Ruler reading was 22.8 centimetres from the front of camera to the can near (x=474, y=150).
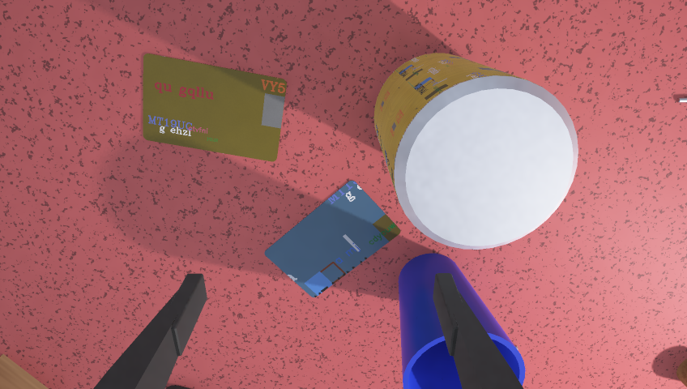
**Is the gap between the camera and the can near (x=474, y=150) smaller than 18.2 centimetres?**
No

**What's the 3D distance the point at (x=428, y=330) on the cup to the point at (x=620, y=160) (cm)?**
24.6 centimetres

